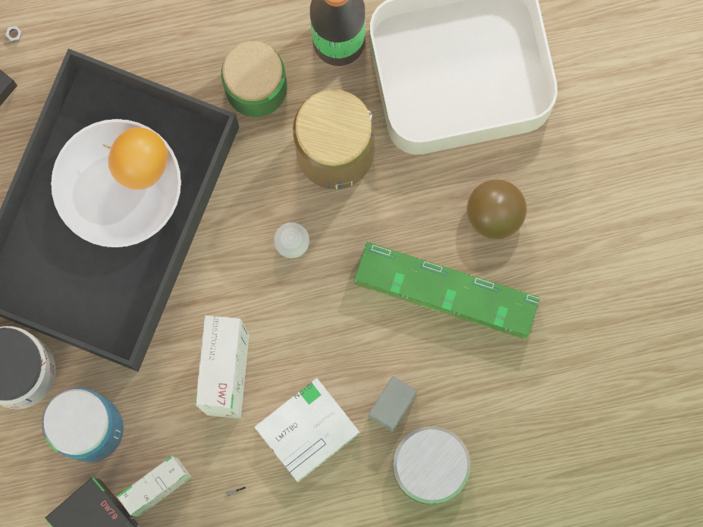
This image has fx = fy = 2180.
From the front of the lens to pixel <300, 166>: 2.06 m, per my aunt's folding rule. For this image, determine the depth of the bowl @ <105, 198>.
about 2.07 m

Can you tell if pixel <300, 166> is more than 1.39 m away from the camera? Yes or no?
yes

